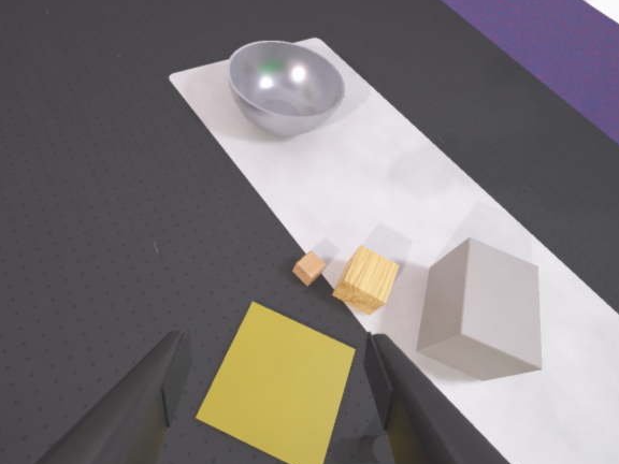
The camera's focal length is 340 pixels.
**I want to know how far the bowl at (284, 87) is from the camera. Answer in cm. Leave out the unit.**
44.1

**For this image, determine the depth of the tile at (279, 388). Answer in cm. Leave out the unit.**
26.4

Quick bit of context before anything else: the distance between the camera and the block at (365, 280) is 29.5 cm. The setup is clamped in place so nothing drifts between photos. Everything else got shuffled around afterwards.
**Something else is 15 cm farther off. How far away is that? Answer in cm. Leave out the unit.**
44.5

